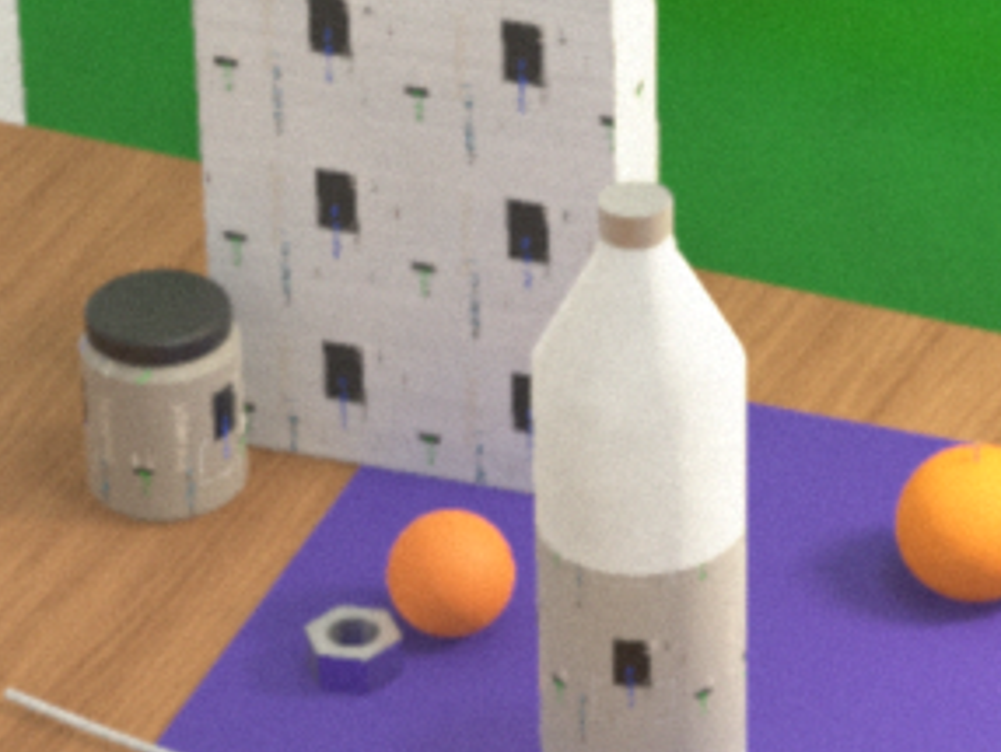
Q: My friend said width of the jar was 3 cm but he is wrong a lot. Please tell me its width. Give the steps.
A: Distance ≈ 316.4 cm
Edge pixels: (86, 400), (240, 392)
Size in pixels = √((240 - 86)² + (400 - 392)²) = 154 px
Focal length ≈ 6870 px
True size = distance · size in pixels / focal length = 316.4 · 154 / 6870 = 7.1 cm
